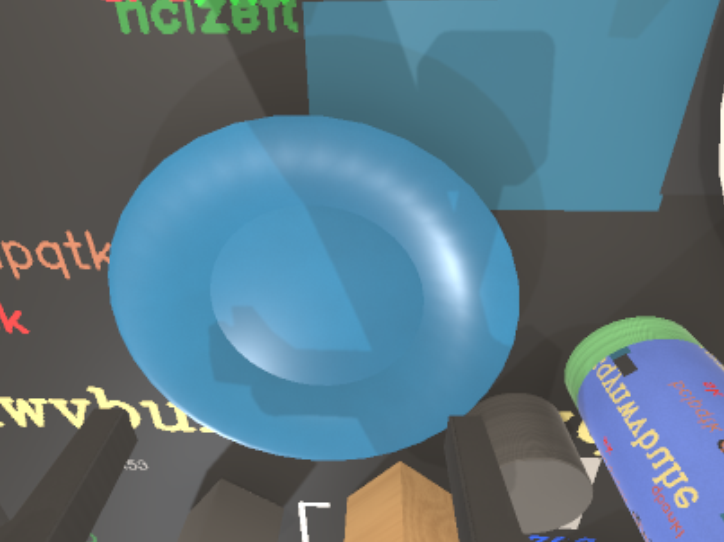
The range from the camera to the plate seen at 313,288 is 18.3 cm.
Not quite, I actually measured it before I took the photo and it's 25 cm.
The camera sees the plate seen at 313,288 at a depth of 25 cm.
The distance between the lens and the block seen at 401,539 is 27.8 cm.
